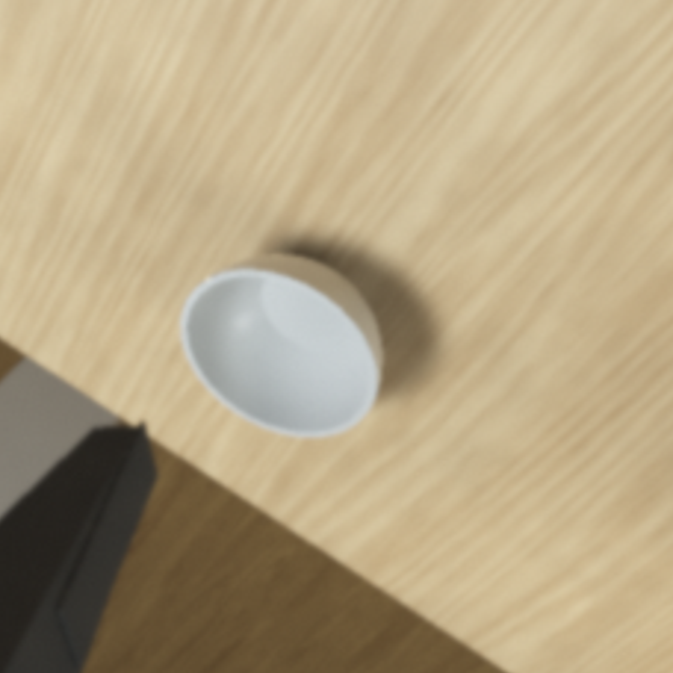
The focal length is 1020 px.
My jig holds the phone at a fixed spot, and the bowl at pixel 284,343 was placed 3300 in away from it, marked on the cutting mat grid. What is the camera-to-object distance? About 21.4 in, going by the photo. Is 3300 in a typo?
